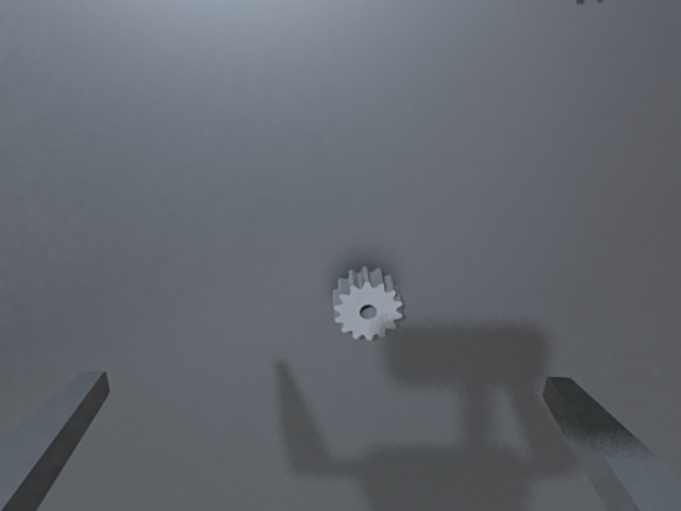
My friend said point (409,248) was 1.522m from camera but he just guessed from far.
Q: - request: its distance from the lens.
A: Around 0.236m
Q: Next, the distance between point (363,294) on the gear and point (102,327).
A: Around 0.14m
